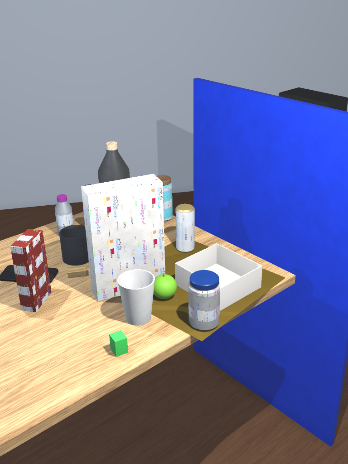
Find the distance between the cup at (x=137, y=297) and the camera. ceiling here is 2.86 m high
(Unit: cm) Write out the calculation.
Physical size ~ 13.0 cm
Edges: (134, 269), (145, 323)
Size in pixels = sqrt((145 - 134)**2 + (323 - 269)**2) = 55 px
Focal length ~ 560 px
Distance = focal length * physical size / size in pixels = 560 * 13.0 / 55 = 132.4 cm
